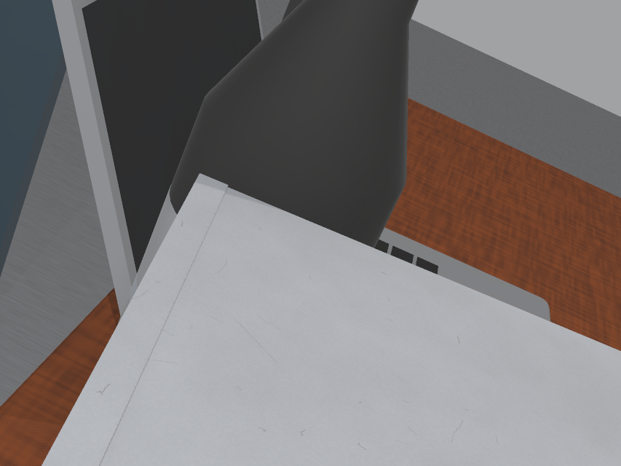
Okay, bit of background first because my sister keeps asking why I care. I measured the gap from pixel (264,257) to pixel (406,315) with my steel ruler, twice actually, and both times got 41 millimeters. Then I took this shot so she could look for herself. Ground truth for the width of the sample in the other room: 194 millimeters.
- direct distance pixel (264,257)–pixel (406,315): 41 millimeters
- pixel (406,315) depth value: 291 millimeters
